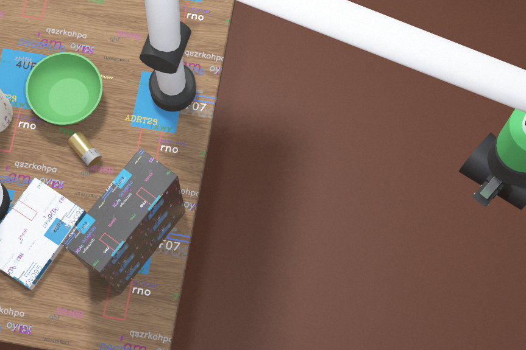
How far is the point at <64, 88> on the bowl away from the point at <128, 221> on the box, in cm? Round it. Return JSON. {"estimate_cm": 35}
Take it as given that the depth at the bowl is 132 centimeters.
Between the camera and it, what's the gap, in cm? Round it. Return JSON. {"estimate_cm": 132}
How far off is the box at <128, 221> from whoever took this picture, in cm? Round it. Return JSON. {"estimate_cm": 106}
